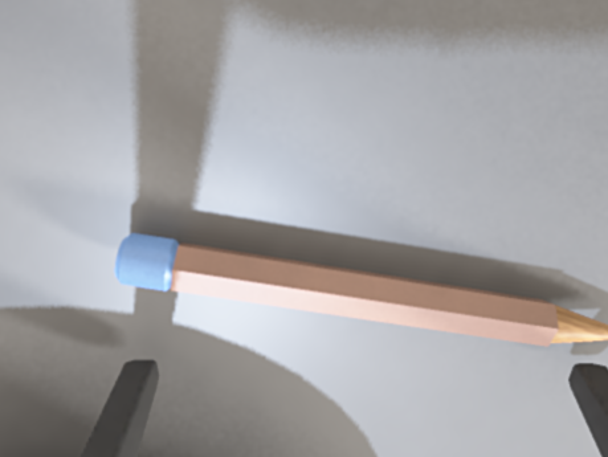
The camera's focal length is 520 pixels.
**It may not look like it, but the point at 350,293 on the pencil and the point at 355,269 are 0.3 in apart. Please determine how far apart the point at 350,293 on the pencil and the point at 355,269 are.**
0.3 in

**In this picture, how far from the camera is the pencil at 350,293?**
about 3.4 in

